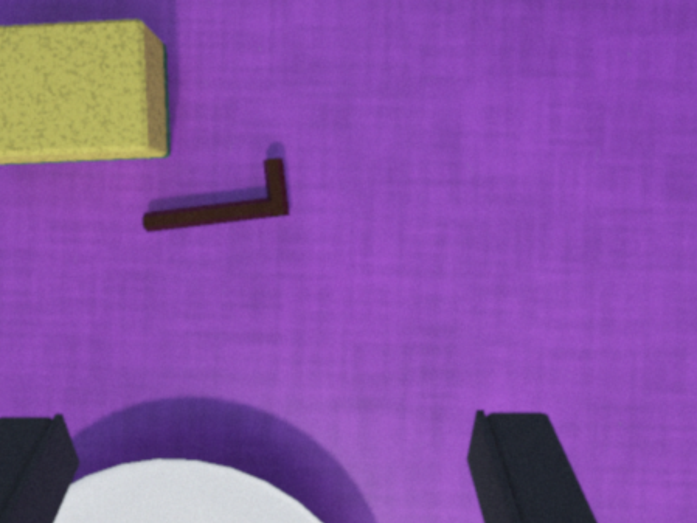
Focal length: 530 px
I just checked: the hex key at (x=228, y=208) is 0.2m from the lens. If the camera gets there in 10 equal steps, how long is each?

That comes to 0.02m.

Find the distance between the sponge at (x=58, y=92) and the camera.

0.174m from the camera.

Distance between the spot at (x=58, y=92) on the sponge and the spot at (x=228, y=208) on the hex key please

Straight line: 0.071m.

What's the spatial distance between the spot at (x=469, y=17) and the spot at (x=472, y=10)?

Straight line: 0.003m.

